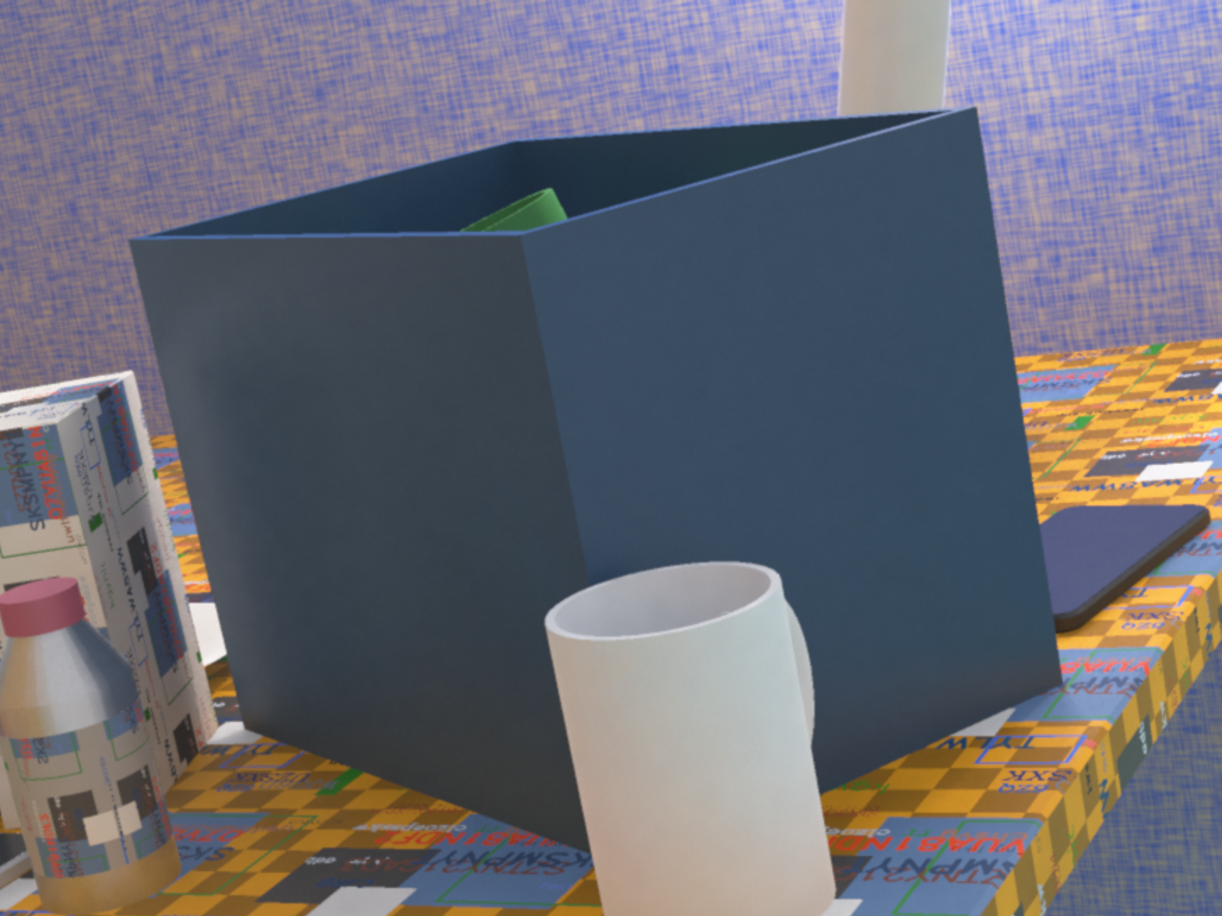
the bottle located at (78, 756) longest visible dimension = 12.2 cm
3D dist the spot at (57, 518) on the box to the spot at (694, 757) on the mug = 33.3 cm
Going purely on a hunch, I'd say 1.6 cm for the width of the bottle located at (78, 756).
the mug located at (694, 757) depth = 72.9 cm
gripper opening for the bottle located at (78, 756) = 5.2 cm
